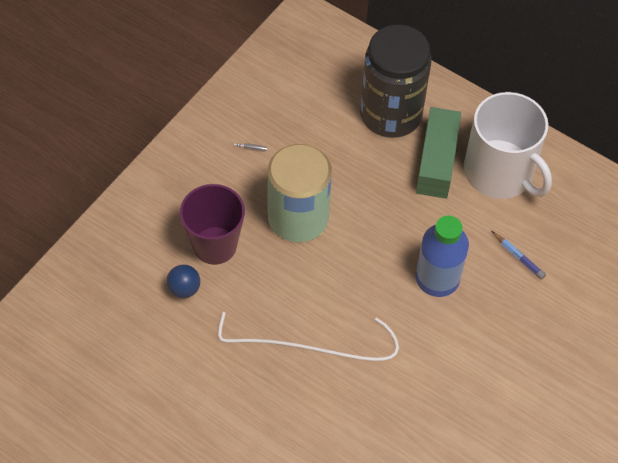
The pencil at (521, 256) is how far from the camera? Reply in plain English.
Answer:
Looks like 5.2 feet.
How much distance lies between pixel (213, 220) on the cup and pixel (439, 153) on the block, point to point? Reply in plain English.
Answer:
~0.9 feet
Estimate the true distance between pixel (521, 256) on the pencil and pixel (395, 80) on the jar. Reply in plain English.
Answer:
~0.8 feet
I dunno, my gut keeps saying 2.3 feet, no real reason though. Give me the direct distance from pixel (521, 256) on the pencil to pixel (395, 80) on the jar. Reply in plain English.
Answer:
They're about 0.8 feet apart.
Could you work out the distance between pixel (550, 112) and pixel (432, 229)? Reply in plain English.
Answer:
The distance is about 2 feet.
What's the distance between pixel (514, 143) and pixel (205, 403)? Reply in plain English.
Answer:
About 1.7 feet, straight-line.
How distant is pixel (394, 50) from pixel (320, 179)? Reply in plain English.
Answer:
0.6 feet or so.
